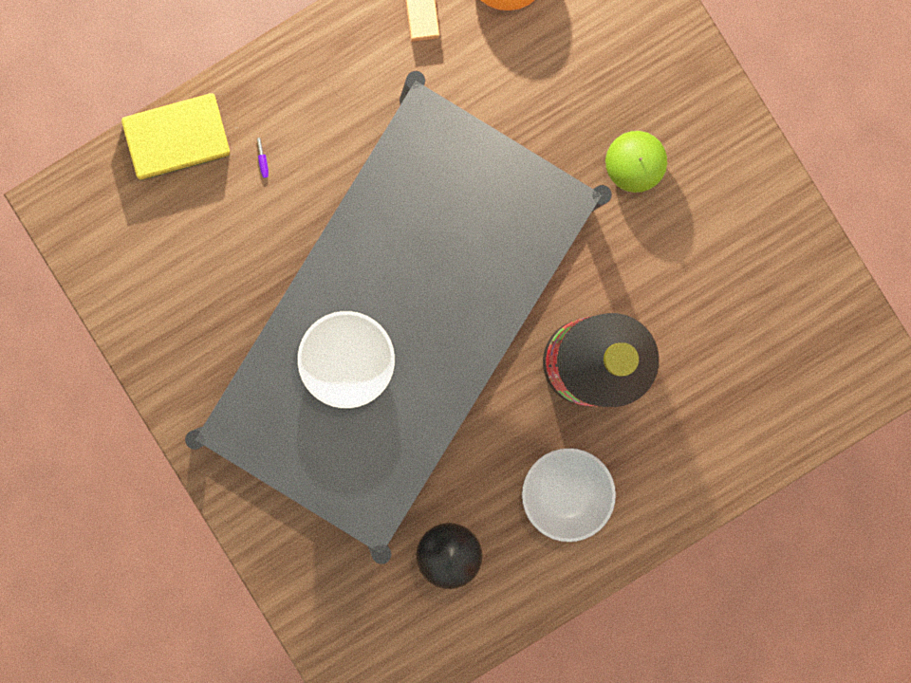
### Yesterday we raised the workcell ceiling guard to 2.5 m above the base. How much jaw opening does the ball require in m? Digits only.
0.07

